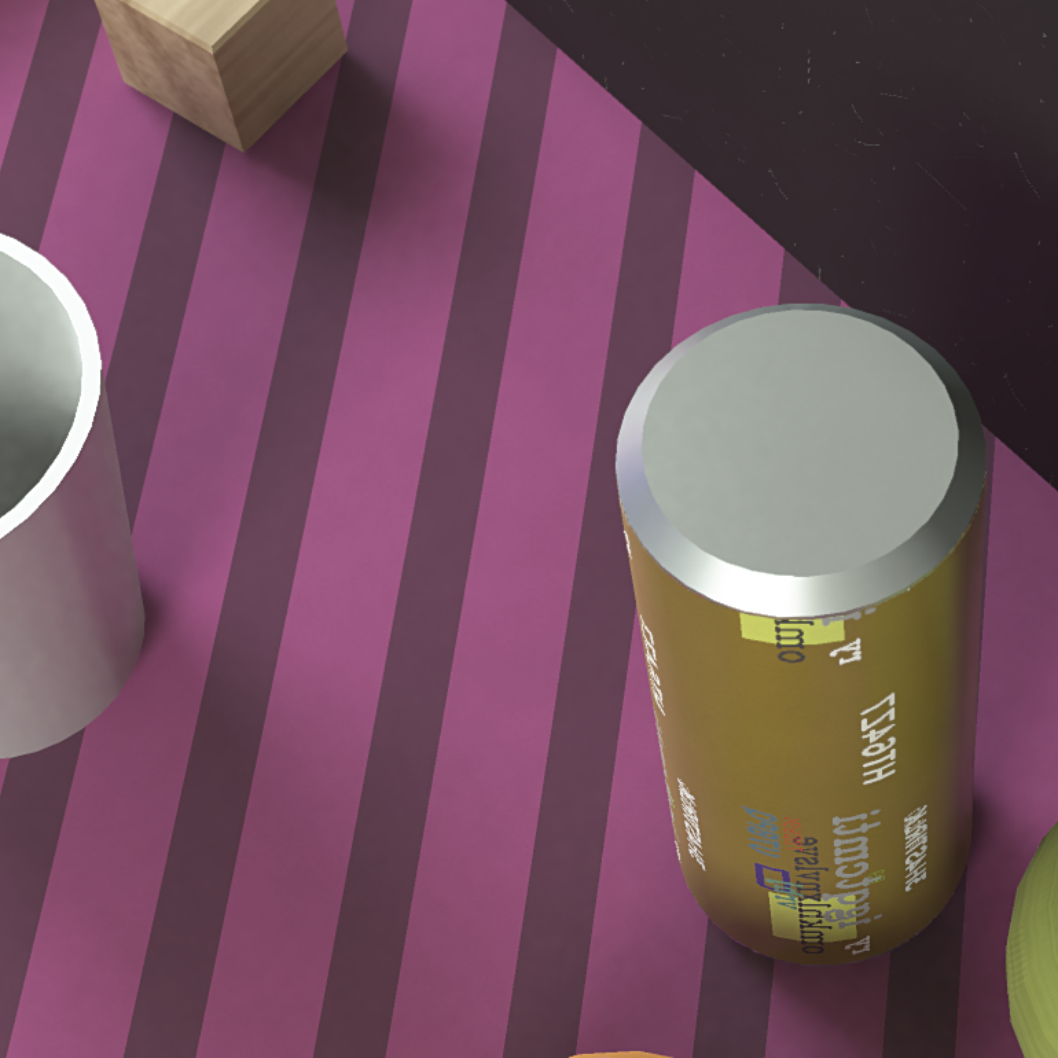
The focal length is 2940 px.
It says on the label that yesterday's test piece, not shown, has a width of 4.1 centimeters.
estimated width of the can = 5.1 centimeters
